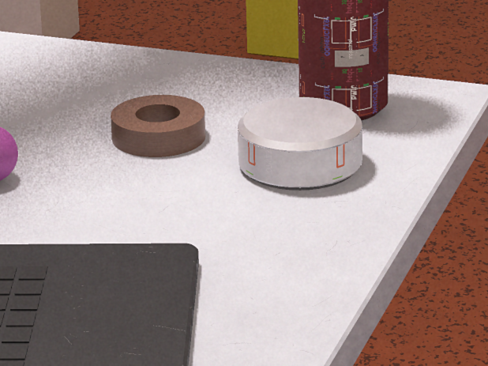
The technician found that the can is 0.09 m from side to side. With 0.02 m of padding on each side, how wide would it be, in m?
0.13 m
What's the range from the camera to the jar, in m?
1.54 m
